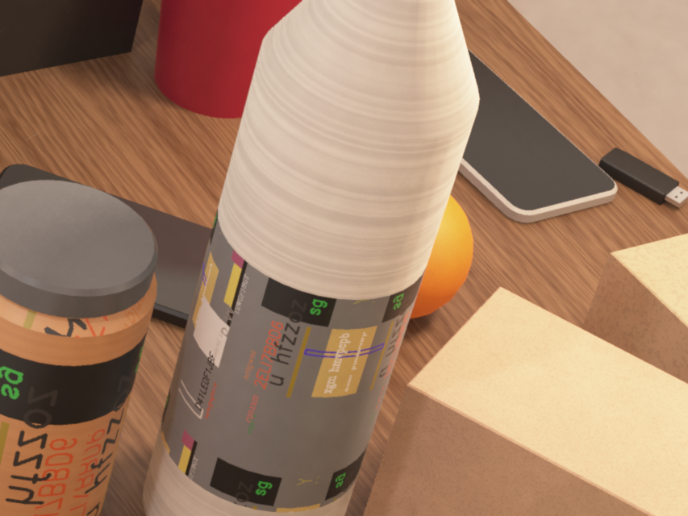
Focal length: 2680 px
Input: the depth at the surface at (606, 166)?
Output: 146.2 cm
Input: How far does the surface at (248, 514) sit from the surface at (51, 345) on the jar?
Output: 12.5 cm
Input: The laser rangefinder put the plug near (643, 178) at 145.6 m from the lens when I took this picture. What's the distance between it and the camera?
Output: 145.6 m can't be right. It looks like about 145.6 cm.
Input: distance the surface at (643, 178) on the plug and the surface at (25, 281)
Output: 51 cm
